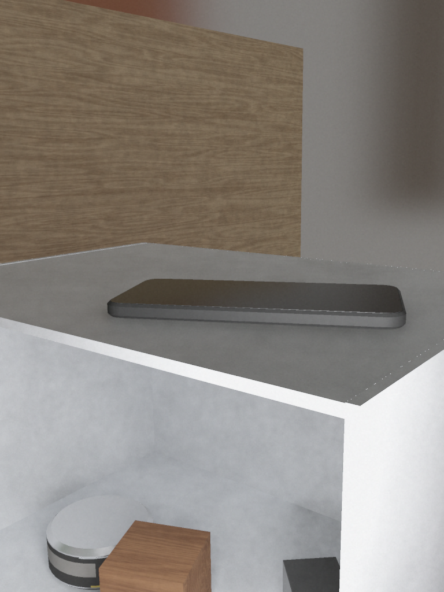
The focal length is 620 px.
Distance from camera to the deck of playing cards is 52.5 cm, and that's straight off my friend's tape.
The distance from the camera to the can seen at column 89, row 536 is 48.2 cm.
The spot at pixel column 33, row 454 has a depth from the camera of 57.2 cm.
